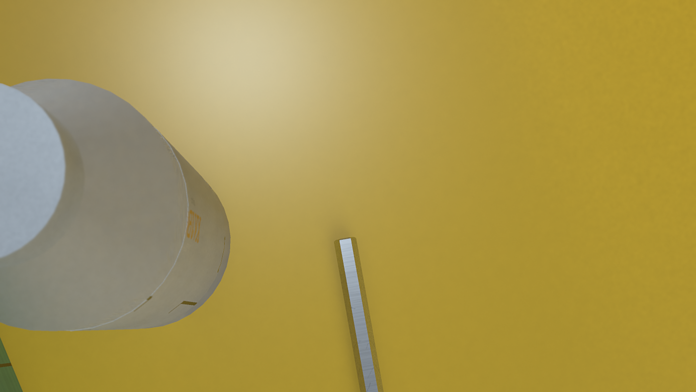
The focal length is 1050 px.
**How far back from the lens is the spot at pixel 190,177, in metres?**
About 0.245 metres.

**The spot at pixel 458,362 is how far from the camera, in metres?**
0.314 metres.

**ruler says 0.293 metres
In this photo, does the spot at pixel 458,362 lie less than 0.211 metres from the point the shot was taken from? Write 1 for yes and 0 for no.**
0

